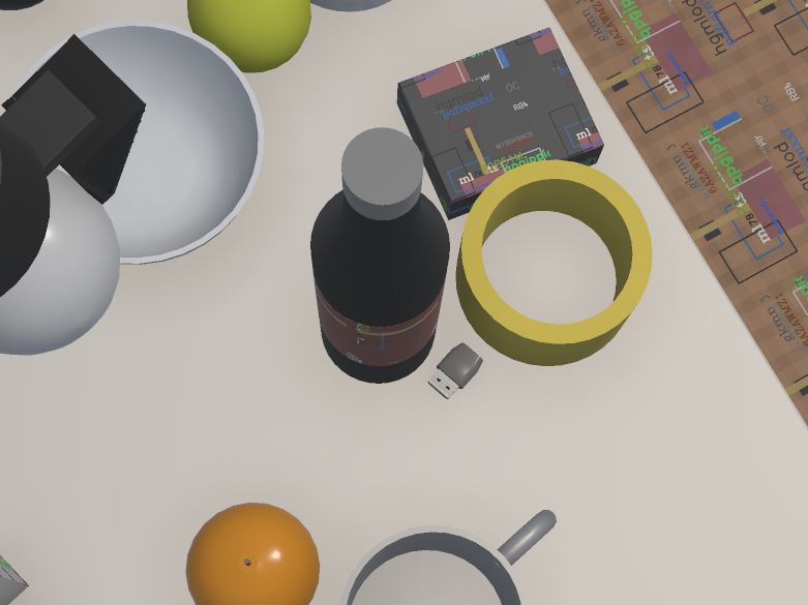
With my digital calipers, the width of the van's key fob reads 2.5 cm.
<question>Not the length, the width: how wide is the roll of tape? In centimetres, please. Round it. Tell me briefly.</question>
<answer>9 cm, roughly.</answer>
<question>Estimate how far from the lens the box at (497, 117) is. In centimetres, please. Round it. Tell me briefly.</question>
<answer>It's roughly 74 cm from the lens.</answer>
